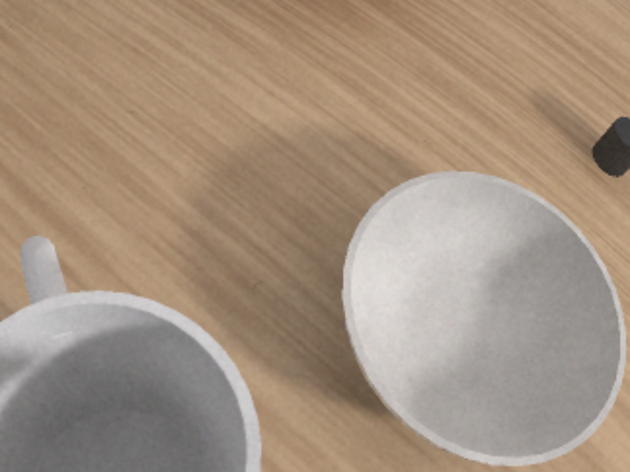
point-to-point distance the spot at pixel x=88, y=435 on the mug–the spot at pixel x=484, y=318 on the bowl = 16.3 centimetres
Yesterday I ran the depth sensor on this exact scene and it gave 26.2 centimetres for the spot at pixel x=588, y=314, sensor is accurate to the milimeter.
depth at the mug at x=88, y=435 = 21.5 centimetres
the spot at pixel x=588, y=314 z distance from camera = 26.2 centimetres
